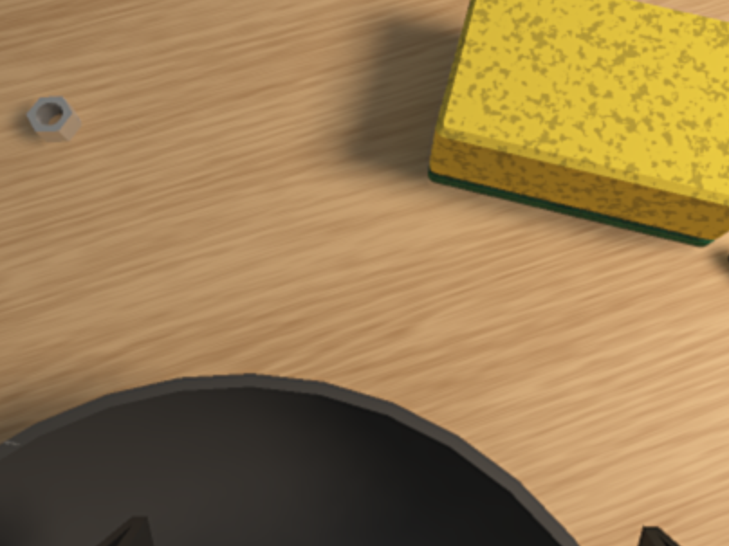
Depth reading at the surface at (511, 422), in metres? ~0.168m
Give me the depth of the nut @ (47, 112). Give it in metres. ~0.201m
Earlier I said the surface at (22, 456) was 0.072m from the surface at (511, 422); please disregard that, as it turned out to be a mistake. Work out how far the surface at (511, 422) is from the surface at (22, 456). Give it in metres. ~0.125m
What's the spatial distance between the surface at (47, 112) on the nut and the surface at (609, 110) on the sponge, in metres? ~0.179m
